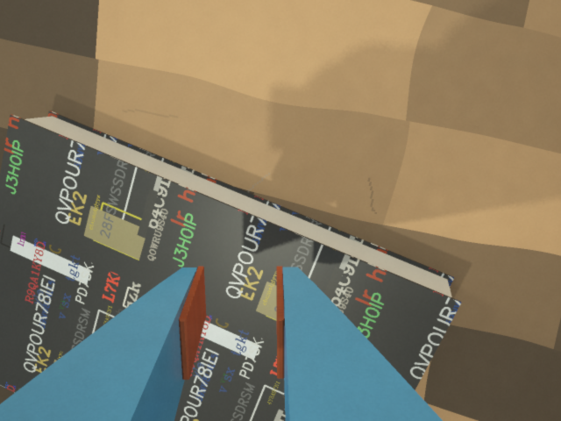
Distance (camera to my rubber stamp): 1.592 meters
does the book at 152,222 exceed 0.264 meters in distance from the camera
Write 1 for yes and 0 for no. 0
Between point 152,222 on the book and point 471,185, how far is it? 0.115 meters
